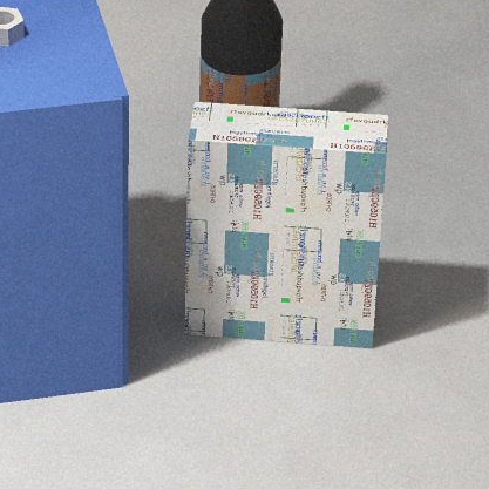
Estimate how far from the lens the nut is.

Roughly 2.11 metres from the viewpoint.

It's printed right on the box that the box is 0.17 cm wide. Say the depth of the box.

Roughly 2.21 metres from the viewpoint.

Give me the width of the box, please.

0.17 cm can't be right. It looks like about 0.17 metres.

